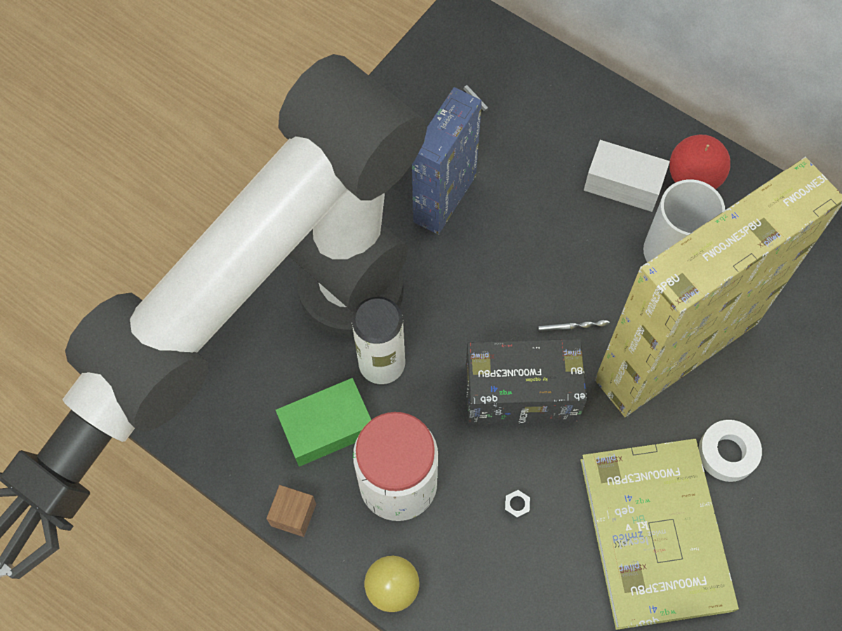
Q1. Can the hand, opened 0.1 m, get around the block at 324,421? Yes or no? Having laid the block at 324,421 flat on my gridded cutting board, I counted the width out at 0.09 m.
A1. yes

